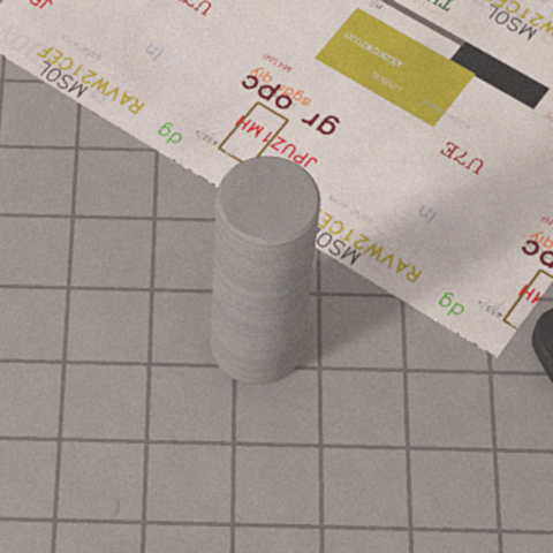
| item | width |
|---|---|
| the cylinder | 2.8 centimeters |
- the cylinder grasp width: 2.8 centimeters.
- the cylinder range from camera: 55.3 centimeters.
